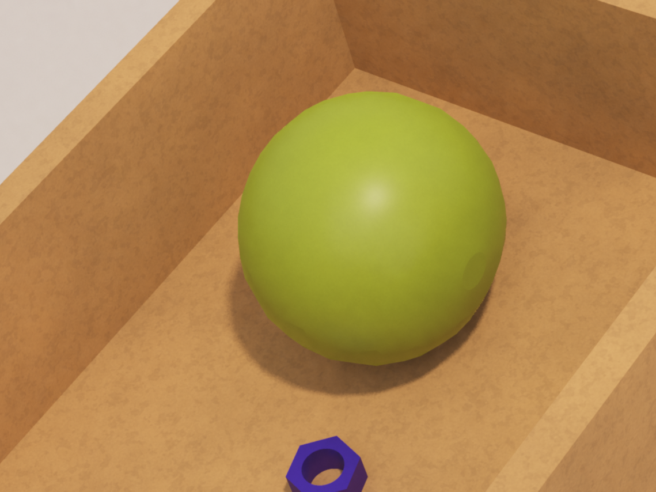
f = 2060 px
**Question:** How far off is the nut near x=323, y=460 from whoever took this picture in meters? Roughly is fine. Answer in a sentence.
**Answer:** I'd estimate 0.6 m.

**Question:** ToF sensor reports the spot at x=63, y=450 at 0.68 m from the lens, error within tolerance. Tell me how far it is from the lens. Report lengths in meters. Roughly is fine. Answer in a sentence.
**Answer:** You said it's 0.68 m.

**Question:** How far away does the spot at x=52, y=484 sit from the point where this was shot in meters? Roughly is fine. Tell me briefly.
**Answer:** 0.67 m.

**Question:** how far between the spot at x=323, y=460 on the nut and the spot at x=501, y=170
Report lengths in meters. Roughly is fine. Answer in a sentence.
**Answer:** It comes to 0.13 m.

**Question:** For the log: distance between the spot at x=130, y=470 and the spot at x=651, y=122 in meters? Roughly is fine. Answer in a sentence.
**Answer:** I get 0.2 m.

